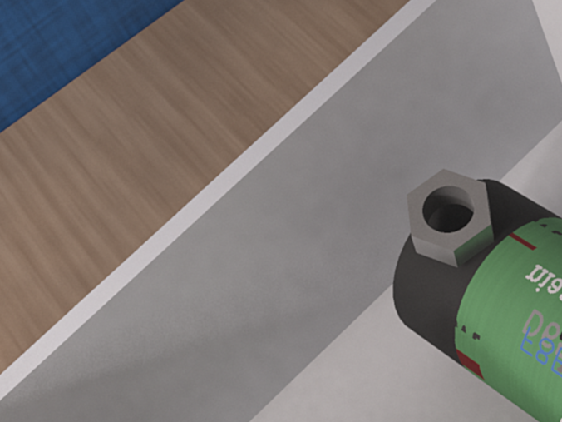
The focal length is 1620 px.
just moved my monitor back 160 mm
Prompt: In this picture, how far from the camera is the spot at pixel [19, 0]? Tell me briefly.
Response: Around 929 mm.

